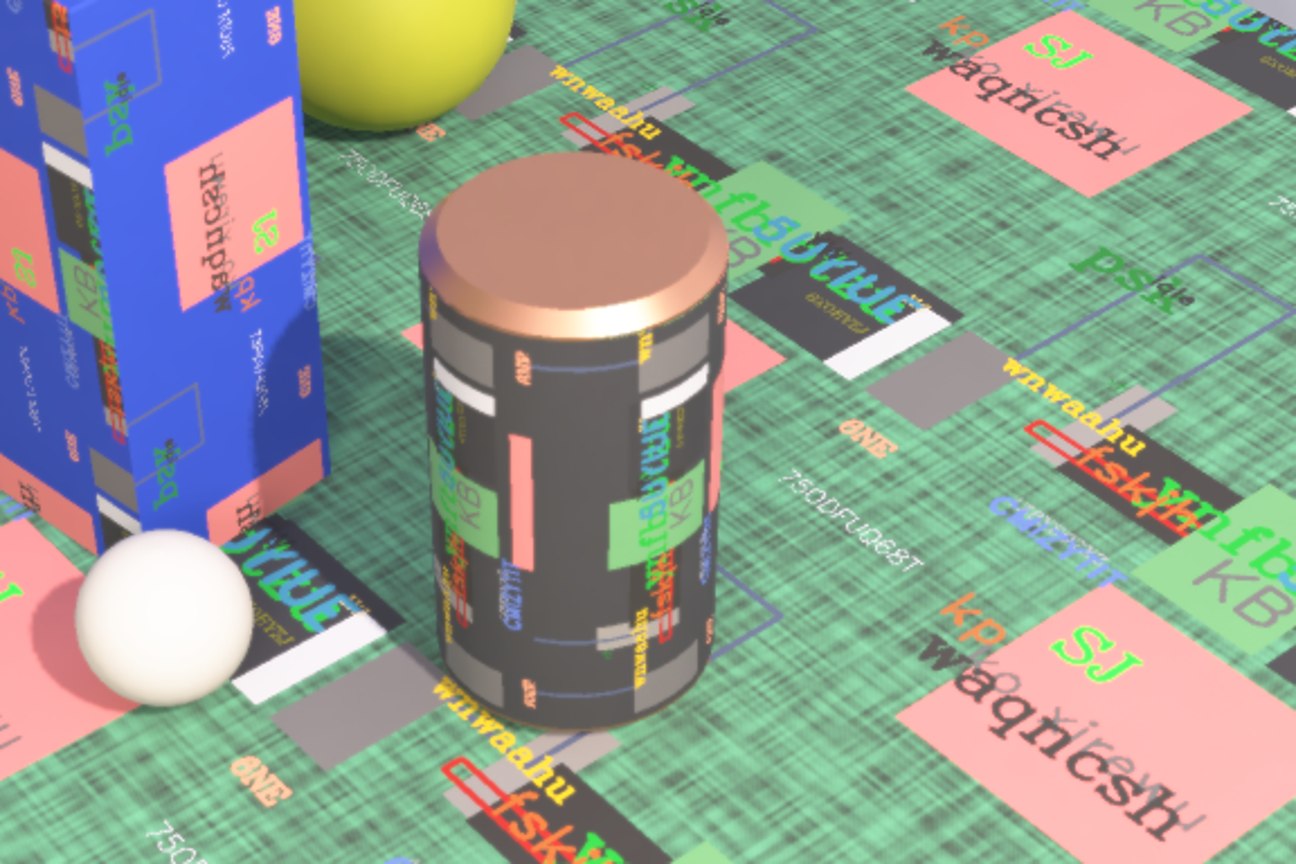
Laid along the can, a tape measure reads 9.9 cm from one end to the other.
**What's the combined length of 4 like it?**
39.6 cm.

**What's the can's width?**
4.8 cm.

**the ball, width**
3 cm.

